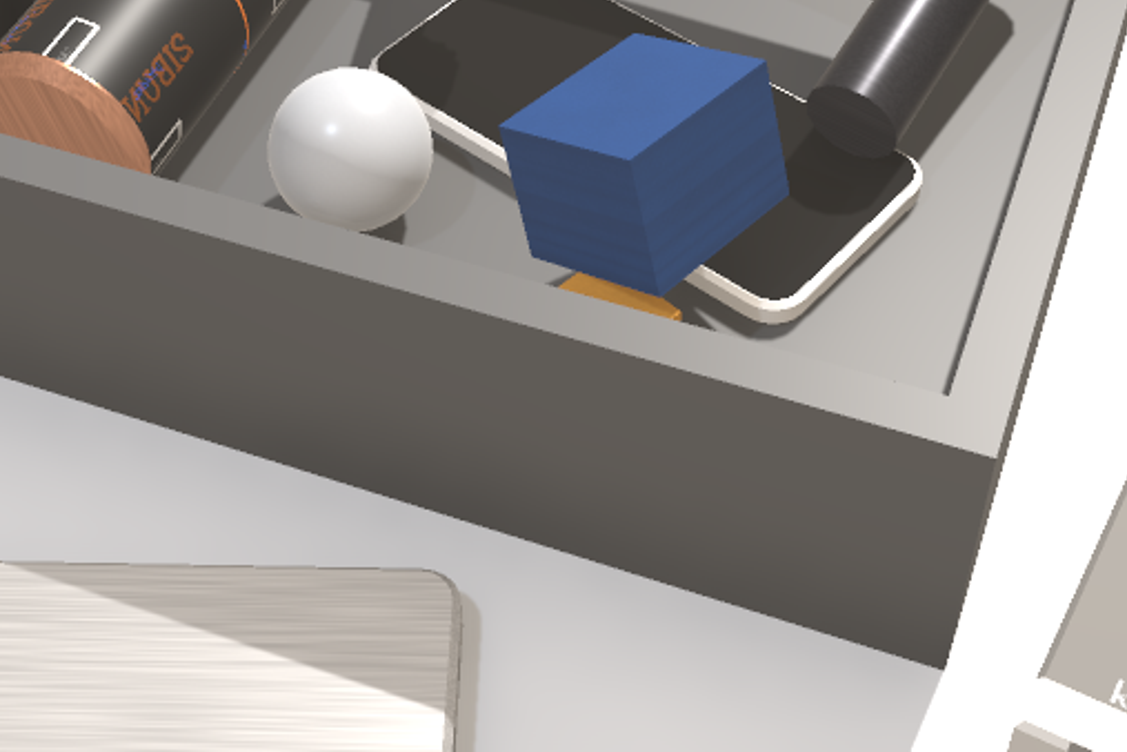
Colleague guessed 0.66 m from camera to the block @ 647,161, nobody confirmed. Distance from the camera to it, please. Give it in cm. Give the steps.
Actual size ≈ 7.0 cm
Edges: (529, 245), (768, 82)
Size in the image = sqrt((768 - 529)^2 + (245 - 82)^2) = 289 px
Focal length ≈ 2060 px
Distance from the camera = focal length * actual size / size in the image = 2060 * 7.0 / 289 = 49.9 cm
